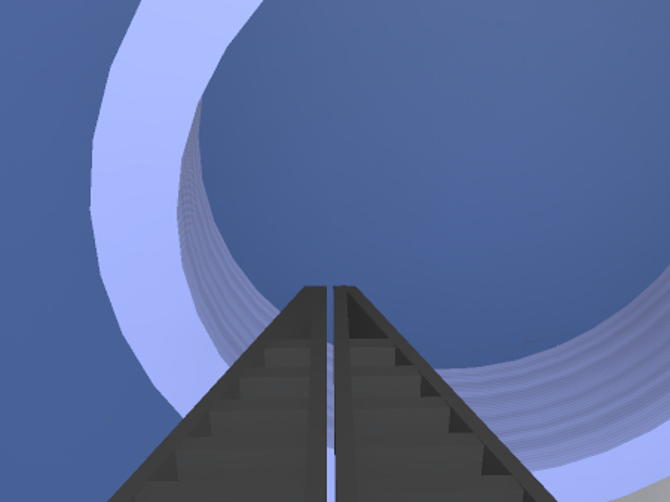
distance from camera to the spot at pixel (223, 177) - 4.5 inches
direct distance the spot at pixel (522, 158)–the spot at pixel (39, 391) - 3.3 inches
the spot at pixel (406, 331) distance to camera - 5.1 inches
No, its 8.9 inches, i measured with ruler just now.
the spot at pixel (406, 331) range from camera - 8.9 inches
